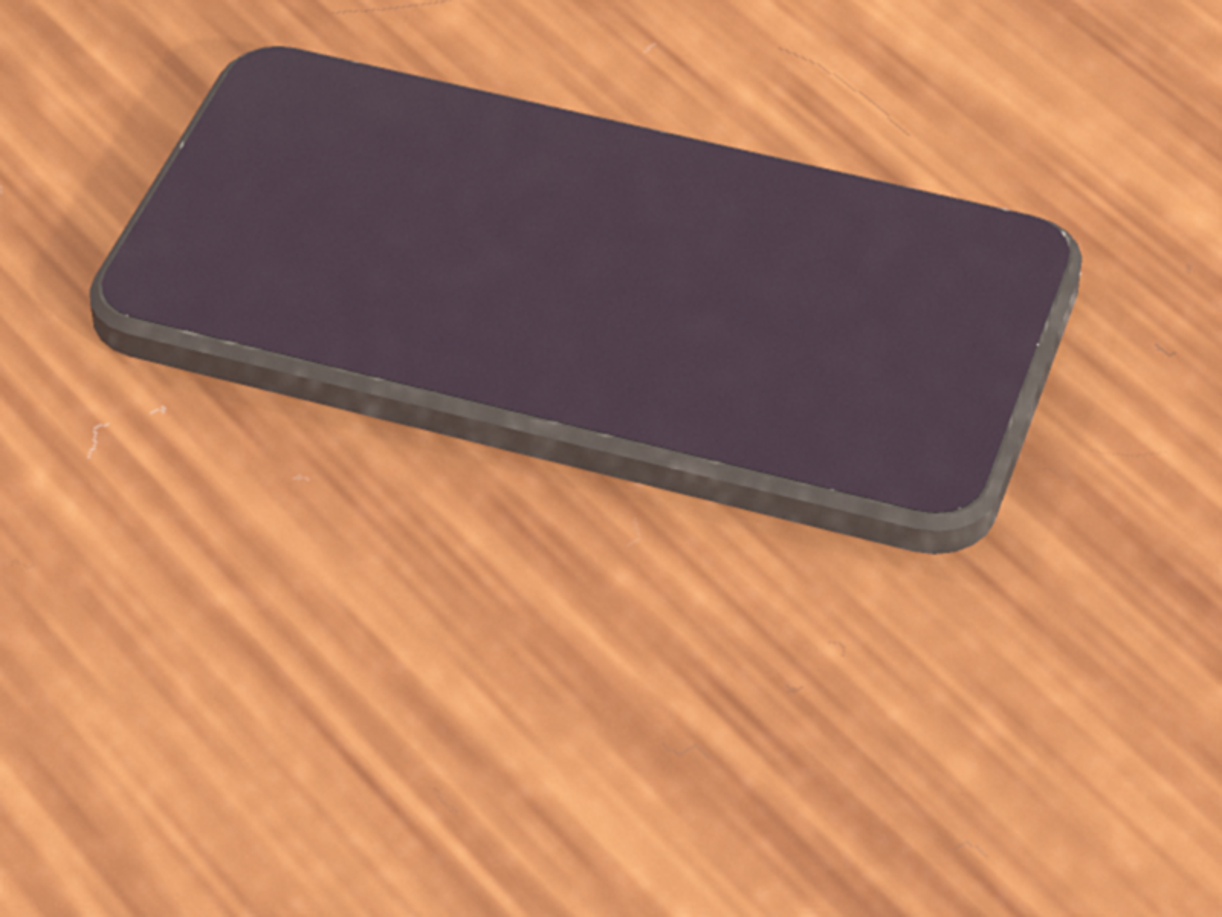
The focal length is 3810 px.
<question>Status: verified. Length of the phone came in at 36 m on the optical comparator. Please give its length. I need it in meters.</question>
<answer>Roughly 0.141 m. The 36 m figure must have the wrong number or unit.</answer>
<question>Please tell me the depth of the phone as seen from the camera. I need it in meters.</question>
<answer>approximately 0.571 m</answer>
